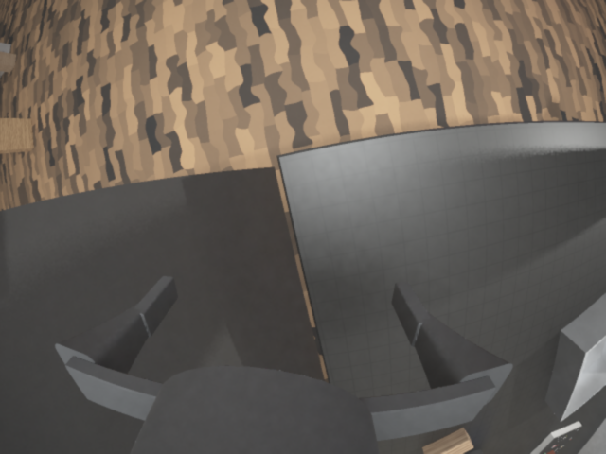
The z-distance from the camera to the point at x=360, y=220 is 19.8 cm.
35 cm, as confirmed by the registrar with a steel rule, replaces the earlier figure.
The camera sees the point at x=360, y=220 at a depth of 35 cm.
